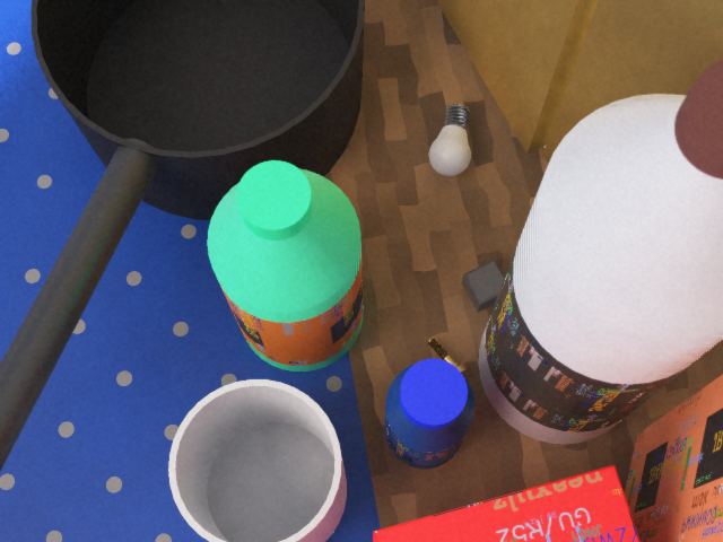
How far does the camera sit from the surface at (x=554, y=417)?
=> 0.516 m.
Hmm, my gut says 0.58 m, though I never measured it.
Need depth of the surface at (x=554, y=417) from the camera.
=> 0.516 m.
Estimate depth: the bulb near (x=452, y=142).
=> 0.606 m.
